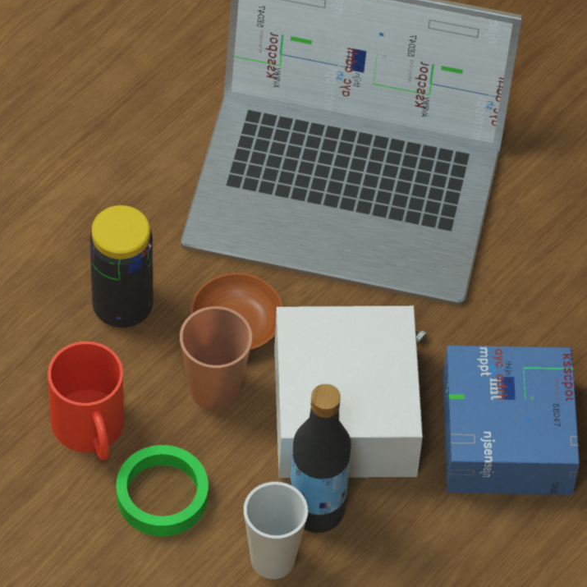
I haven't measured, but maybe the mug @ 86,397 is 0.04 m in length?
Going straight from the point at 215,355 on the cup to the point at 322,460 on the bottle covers 0.26 m.
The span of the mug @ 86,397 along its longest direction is 0.12 m.
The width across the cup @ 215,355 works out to 0.07 m.
